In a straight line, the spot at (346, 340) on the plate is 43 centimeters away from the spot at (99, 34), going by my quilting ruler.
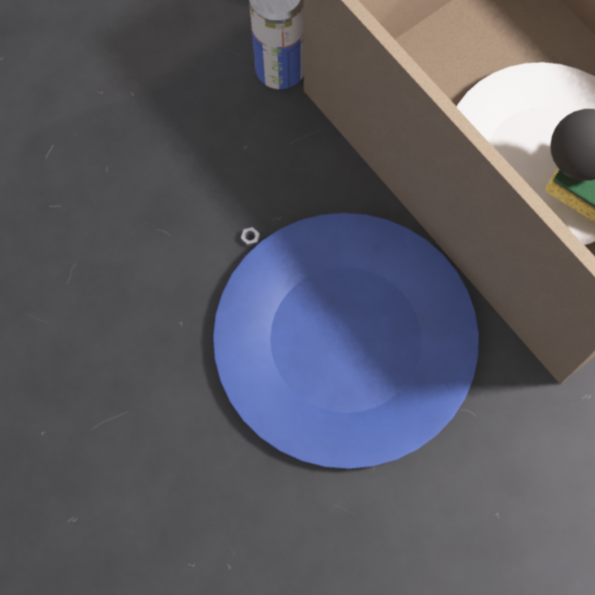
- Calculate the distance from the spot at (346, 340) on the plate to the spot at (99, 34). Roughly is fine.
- 43 centimeters
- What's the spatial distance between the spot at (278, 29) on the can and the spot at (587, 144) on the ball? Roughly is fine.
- 31 centimeters
